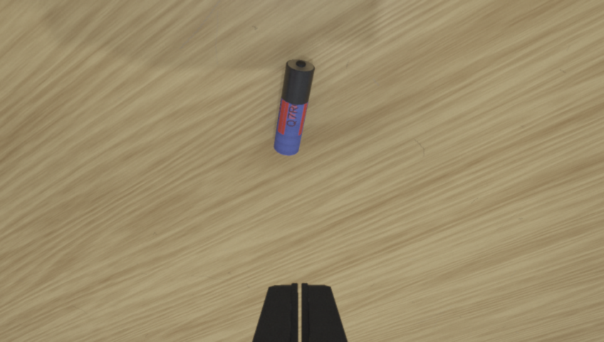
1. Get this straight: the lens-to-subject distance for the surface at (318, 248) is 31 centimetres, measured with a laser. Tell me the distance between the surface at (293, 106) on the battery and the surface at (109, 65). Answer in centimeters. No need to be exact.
10 centimetres
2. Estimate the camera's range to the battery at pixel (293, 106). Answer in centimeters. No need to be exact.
Depth: 21 centimetres.
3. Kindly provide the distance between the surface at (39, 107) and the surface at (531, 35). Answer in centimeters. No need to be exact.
28 centimetres
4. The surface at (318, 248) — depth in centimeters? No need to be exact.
Depth: 31 centimetres.
